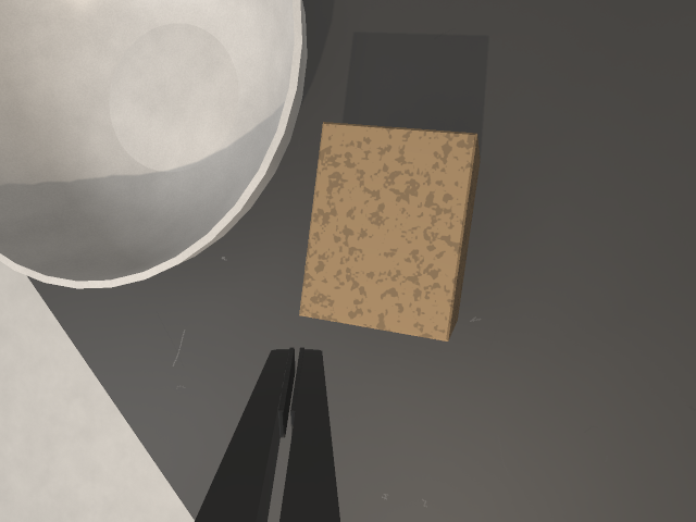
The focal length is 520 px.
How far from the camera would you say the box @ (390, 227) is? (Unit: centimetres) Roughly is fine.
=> 18
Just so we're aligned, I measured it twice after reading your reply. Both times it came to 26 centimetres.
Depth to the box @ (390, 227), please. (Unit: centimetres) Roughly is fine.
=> 26
